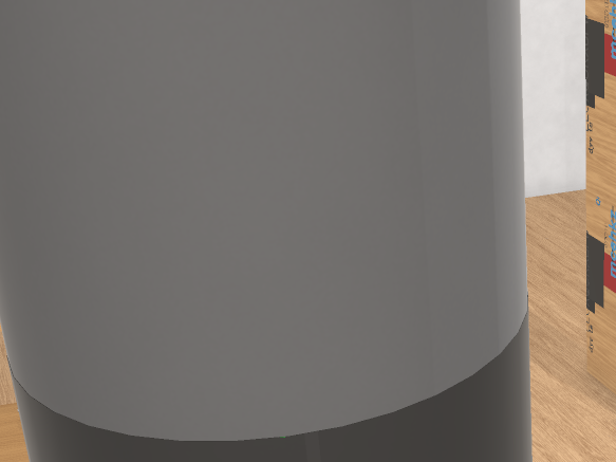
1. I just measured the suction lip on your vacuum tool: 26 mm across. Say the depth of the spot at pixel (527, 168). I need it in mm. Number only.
3132
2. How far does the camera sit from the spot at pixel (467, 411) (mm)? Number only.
182
